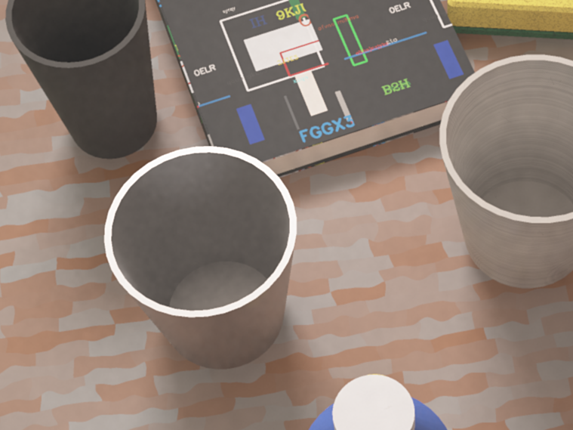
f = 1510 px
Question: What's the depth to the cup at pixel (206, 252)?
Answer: 776 millimetres

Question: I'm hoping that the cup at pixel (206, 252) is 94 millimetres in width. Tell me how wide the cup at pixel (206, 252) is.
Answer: 87 millimetres

